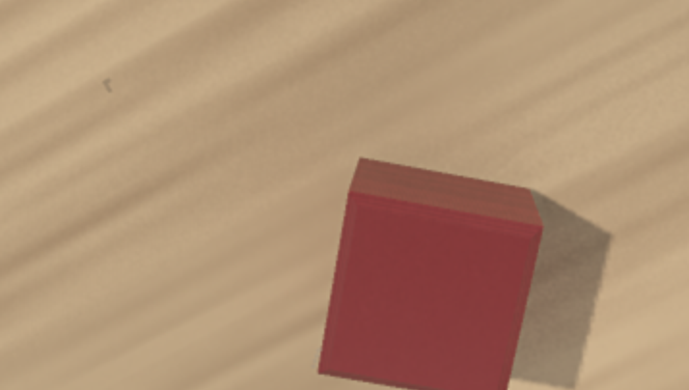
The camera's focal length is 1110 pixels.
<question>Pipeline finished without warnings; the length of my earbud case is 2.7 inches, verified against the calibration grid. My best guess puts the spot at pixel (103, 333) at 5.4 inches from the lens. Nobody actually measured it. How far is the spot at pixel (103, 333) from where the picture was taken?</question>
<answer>Roughly 5.6 inches.</answer>
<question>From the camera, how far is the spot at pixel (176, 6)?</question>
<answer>Roughly 5.2 inches.</answer>
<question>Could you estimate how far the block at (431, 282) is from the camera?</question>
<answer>Roughly 4.6 inches.</answer>
